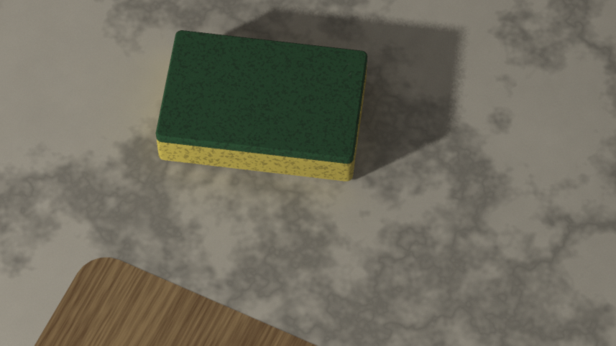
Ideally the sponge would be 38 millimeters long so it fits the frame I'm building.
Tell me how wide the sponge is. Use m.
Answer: 0.068 m.
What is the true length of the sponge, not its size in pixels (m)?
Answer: 0.1 m.
